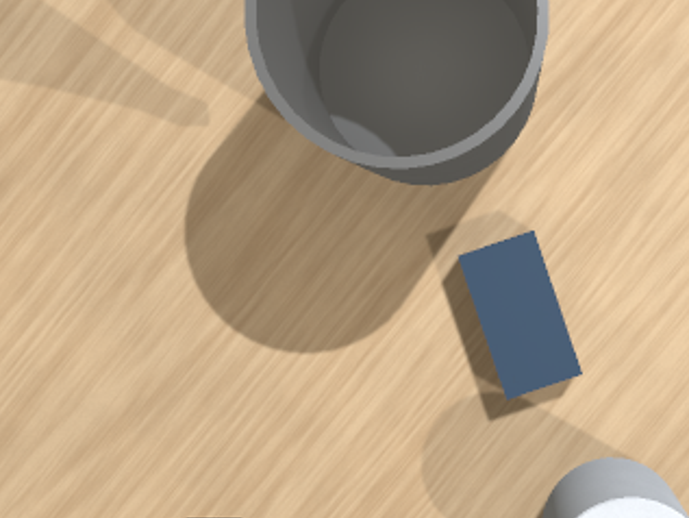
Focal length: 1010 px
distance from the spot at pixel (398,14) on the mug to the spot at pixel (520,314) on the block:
0.111 meters
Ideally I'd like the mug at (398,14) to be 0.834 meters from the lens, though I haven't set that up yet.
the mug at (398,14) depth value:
0.351 meters
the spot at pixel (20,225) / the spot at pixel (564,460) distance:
0.207 meters
